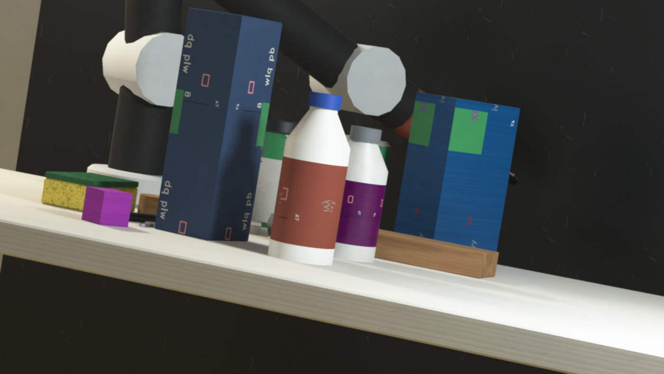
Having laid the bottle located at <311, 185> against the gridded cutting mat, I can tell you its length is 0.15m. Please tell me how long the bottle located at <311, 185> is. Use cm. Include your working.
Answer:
Physical size ≈ 15.0 cm (from the question)
Answer: 15.0 cm
